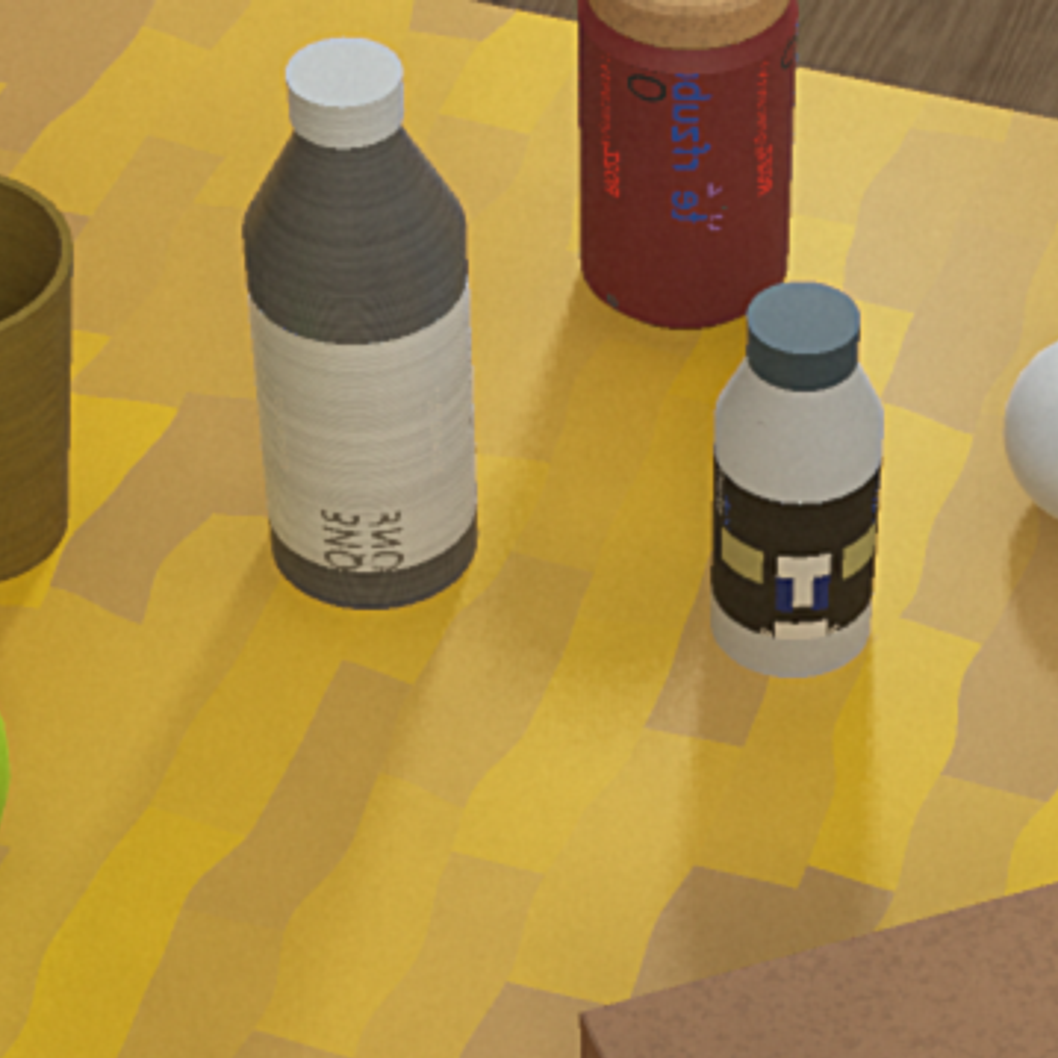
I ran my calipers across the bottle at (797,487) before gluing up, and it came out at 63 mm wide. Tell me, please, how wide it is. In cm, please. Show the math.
Physical span = 6.3 cm (from the question)
No estimate is needed, so the answer is 6.3 cm.
